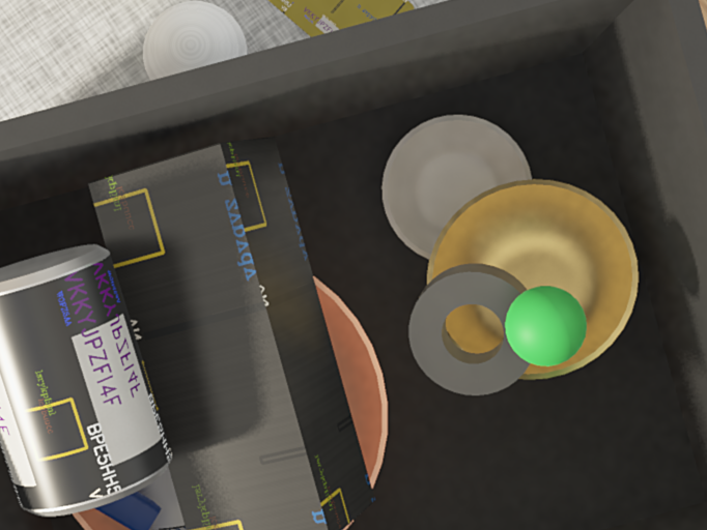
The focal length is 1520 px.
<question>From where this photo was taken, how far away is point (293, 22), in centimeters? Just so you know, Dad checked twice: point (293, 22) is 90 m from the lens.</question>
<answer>About 90 centimetres, going by the photo. Is 90 m a typo?</answer>
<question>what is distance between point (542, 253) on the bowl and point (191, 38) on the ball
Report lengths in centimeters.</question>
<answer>22.9 centimetres.</answer>
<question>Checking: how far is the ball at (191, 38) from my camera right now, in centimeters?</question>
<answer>84 centimetres.</answer>
